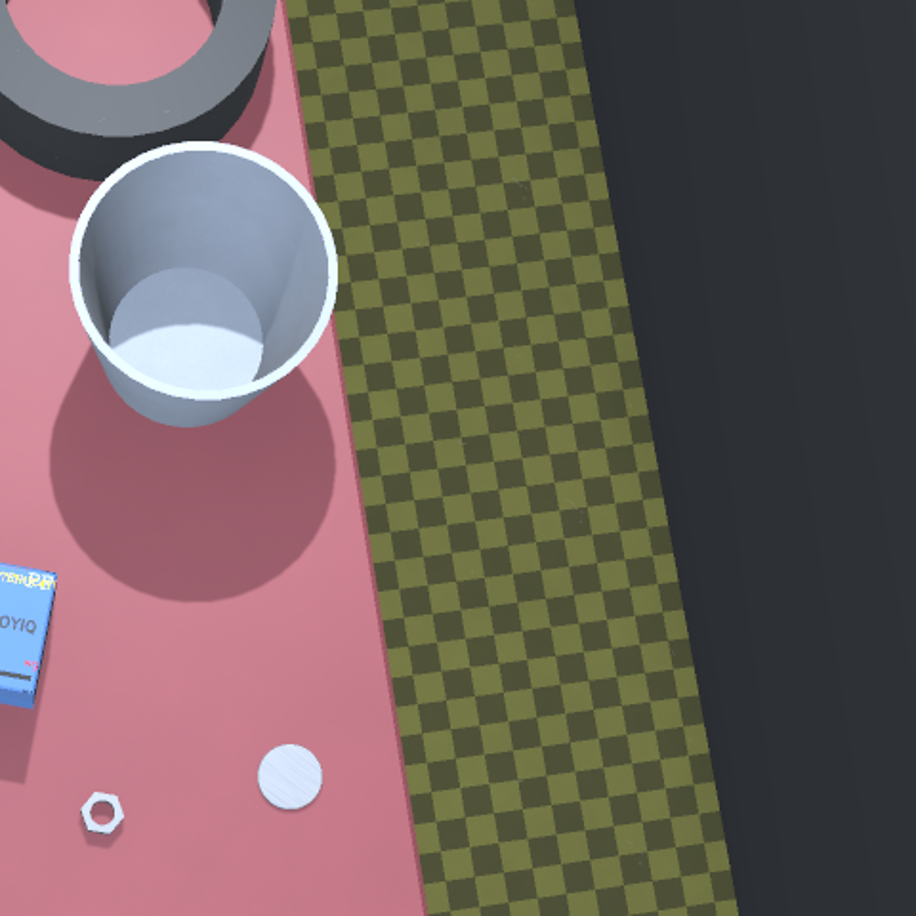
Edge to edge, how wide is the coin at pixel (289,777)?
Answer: 0.8 inches
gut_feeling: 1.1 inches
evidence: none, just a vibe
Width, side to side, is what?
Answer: 0.8 inches
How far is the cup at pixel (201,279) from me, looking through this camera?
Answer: 36.2 inches
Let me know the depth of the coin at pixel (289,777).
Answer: 34.9 inches
